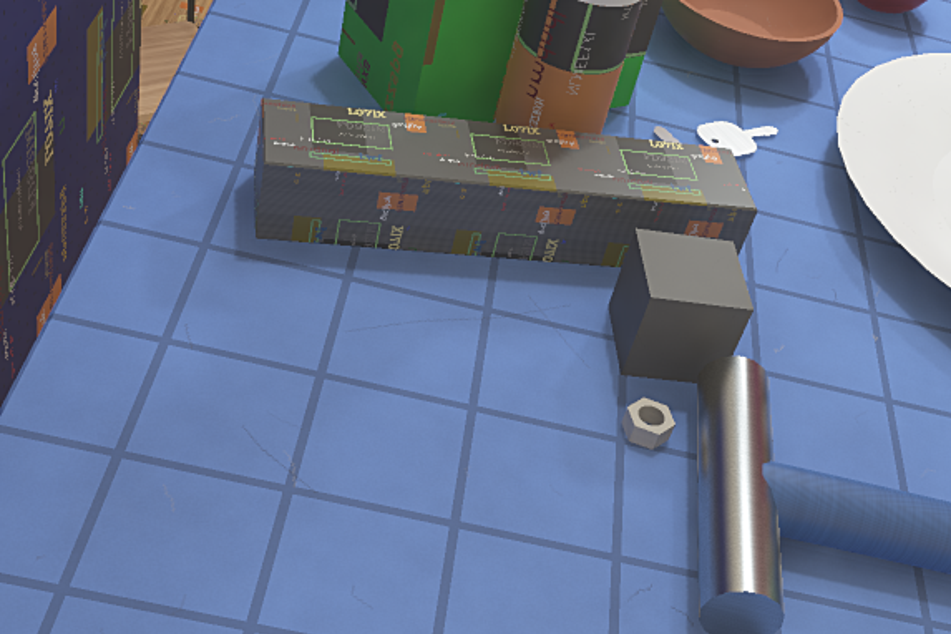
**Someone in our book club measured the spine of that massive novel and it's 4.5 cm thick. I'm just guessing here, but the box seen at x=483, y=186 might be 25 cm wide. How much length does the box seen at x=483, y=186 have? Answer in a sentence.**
The longest visible dimension of the box seen at x=483, y=186 is 20.1 cm.

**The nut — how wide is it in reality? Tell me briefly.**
For the nut, the width is 1.8 cm.

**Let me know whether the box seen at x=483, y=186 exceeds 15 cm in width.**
No

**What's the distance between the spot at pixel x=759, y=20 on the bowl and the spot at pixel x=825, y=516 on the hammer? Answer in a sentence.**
The distance from the spot at pixel x=759, y=20 on the bowl to the spot at pixel x=825, y=516 on the hammer is 37.7 cm.

